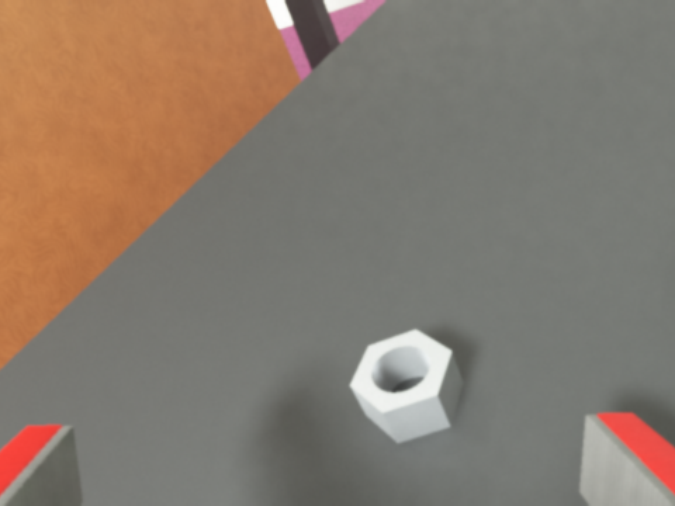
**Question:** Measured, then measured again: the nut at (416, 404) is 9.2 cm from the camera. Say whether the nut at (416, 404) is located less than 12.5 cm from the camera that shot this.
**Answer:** Yes

